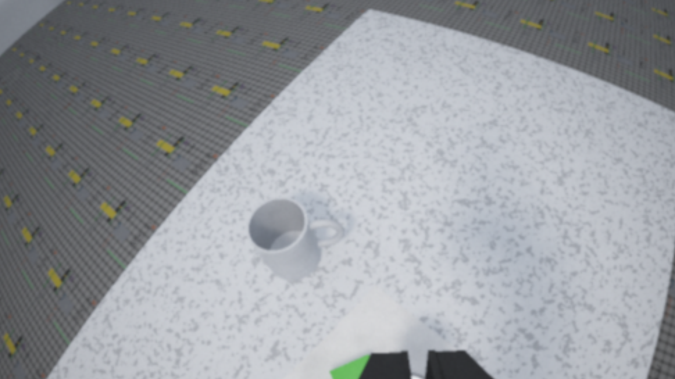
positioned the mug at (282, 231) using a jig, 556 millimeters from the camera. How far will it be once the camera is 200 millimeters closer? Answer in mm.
It works out to 356 millimeters.
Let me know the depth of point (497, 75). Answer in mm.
That's 686 millimeters.
